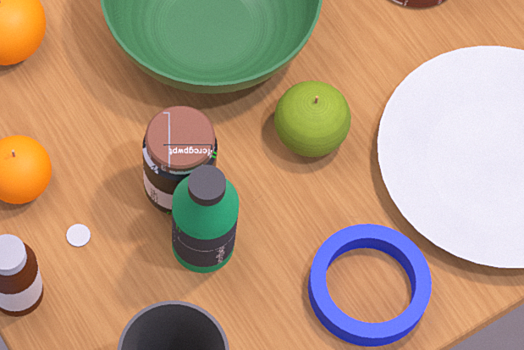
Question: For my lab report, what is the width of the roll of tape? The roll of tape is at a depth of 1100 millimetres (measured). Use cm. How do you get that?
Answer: Distance from the camera = 110.0 cm (your figure)
Opposite edges: (314, 257), (423, 312)
Apparent size = sqrt((423 - 314)^2 + (312 - 257)^2) = 122 px
Focal length ≈ 1370 px
Physical size = distance from the camera * apparent size / focal length = 110.0 * 122 / 1370 = 9.8 cm
